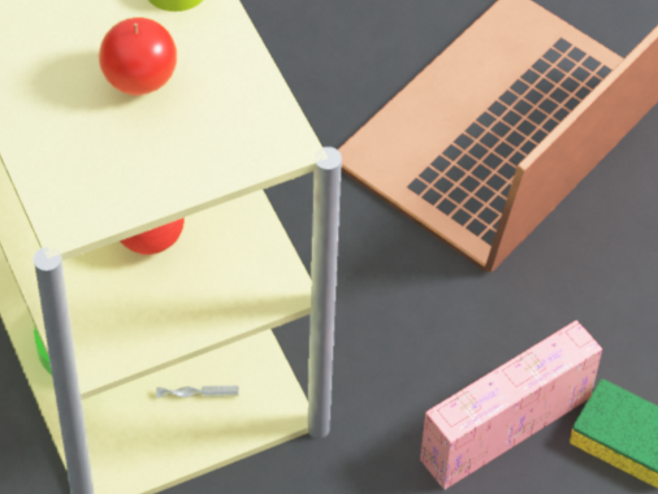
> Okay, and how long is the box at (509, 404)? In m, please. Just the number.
0.19
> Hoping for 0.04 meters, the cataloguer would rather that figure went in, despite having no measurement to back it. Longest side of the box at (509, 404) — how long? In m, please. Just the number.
0.19
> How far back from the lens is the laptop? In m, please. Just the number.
2.2
